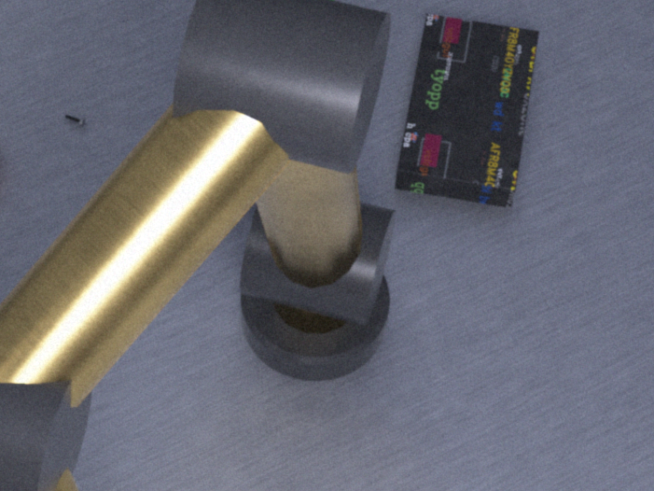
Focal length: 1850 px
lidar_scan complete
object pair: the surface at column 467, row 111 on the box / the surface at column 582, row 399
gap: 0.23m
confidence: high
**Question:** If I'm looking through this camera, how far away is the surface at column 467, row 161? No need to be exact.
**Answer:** 1.33m

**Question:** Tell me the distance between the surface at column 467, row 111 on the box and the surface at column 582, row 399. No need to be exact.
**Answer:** 0.23m

